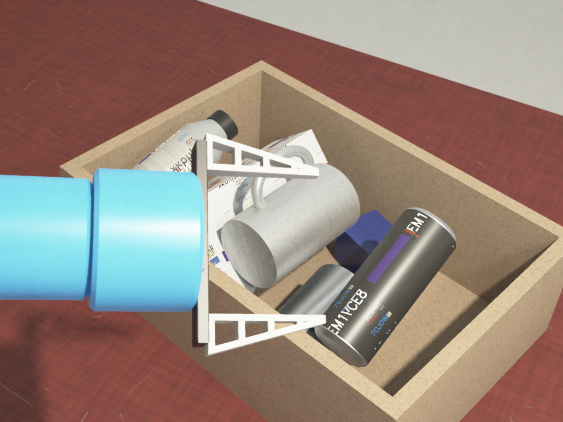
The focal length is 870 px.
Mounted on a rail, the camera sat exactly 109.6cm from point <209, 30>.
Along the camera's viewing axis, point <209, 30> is 109.6cm out.
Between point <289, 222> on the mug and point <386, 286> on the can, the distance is 9.1cm.
